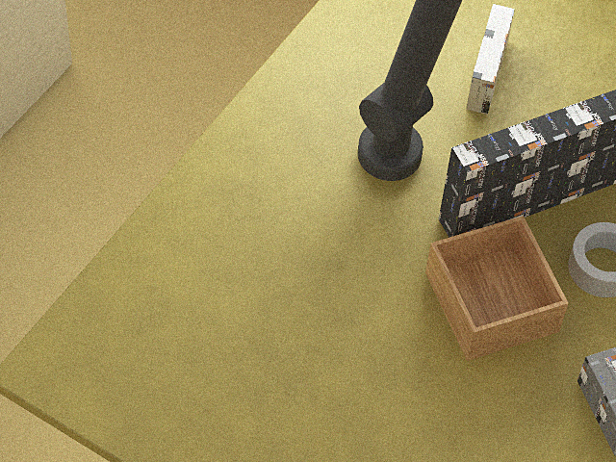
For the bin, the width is 18 cm.
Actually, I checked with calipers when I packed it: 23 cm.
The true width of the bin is 23 cm.
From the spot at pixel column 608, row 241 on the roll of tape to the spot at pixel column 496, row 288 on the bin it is 26 cm.
